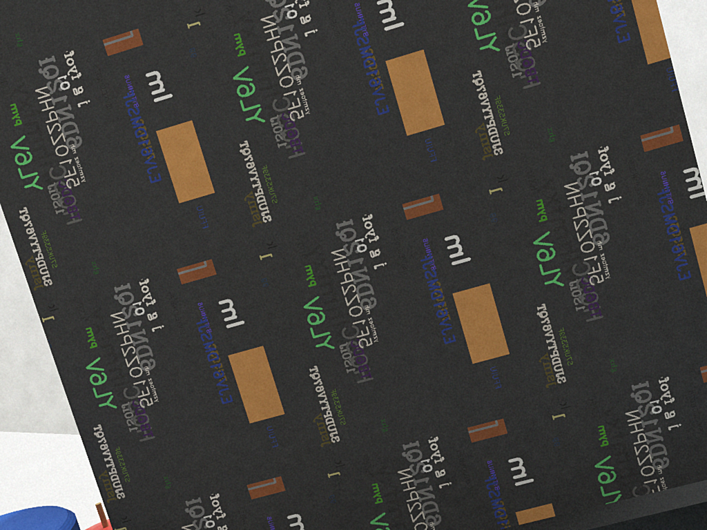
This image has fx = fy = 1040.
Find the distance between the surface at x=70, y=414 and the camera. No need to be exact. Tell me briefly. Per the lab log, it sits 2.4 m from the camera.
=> The depth is 2.4 m.
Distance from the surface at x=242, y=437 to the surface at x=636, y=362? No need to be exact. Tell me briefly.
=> Straight line: 0.09 m.
